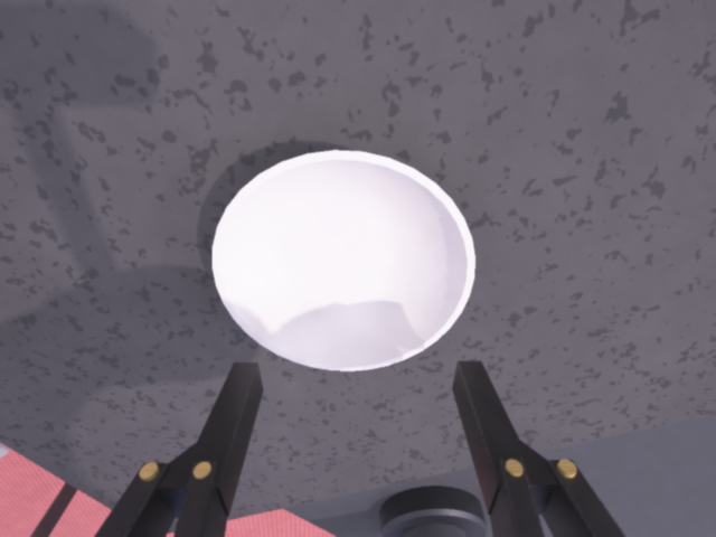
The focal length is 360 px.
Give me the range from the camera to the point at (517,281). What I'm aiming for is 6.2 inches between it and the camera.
7.4 inches
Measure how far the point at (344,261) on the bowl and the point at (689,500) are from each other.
14.7 inches
